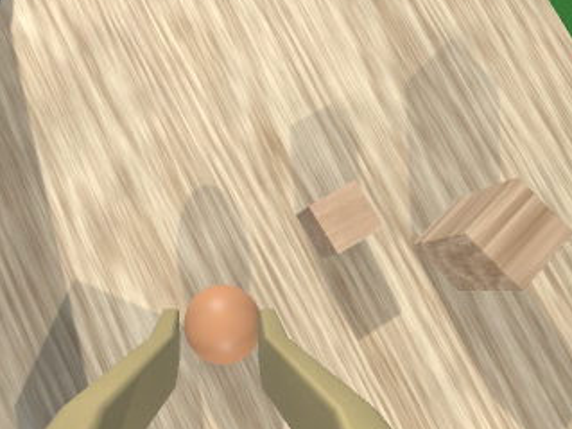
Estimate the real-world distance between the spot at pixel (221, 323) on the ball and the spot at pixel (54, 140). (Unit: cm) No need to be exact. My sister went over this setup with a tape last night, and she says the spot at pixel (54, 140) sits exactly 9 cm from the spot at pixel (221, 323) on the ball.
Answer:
9 cm
